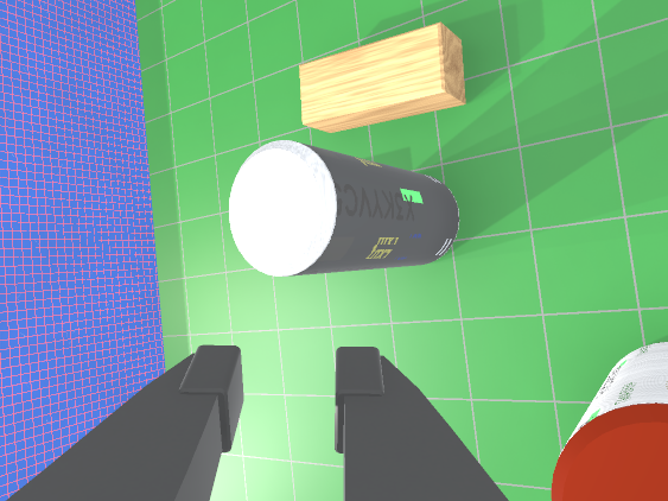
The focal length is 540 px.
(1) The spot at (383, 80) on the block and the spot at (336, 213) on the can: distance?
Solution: Looks like 128mm.
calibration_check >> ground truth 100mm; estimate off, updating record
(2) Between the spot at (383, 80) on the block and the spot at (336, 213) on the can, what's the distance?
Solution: Straight line: 100mm.
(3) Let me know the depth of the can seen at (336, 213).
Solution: 155mm.
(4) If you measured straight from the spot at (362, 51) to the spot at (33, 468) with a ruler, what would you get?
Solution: 459mm
